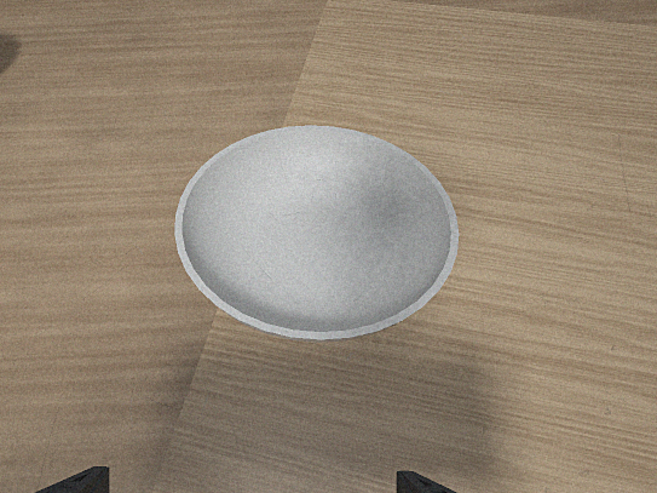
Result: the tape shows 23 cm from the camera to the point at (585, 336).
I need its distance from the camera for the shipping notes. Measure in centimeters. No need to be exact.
23 cm

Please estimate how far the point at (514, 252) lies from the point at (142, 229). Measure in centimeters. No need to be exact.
17 cm

